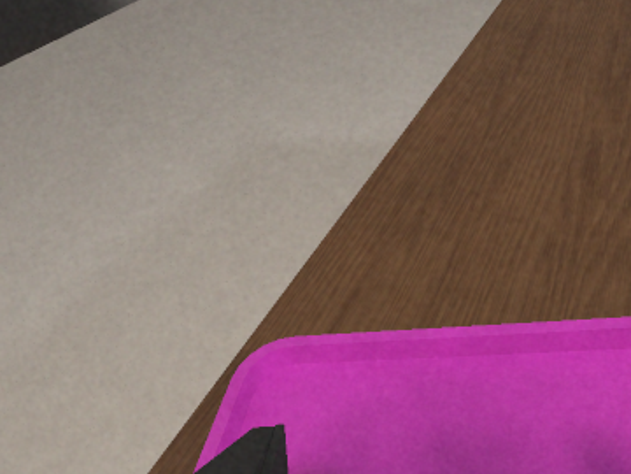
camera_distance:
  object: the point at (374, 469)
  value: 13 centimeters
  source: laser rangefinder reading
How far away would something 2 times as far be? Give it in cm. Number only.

26

